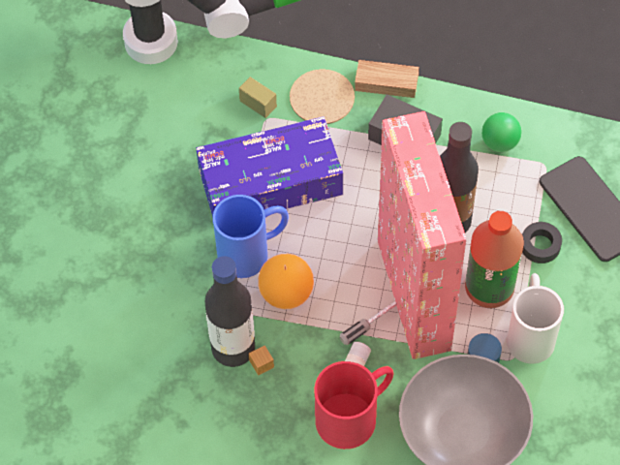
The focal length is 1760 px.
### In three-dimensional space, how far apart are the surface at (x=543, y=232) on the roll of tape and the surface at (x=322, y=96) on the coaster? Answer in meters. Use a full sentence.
Between the surface at (x=543, y=232) on the roll of tape and the surface at (x=322, y=96) on the coaster, the distance is 0.39 meters.

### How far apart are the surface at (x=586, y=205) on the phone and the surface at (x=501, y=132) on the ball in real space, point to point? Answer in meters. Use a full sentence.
The distance from the surface at (x=586, y=205) on the phone to the surface at (x=501, y=132) on the ball is 0.16 meters.

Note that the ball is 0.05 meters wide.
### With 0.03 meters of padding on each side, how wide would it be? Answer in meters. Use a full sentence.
Going by the figure you gave, it's 0.11 meters.

